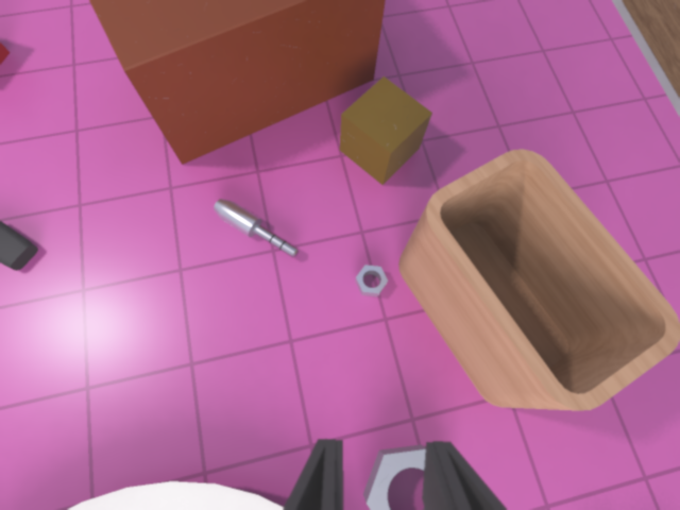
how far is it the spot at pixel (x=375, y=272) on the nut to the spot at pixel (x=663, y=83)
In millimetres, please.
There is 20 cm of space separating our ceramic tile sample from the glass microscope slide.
1639
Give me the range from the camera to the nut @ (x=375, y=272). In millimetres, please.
246
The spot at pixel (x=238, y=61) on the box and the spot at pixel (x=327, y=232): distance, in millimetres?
106
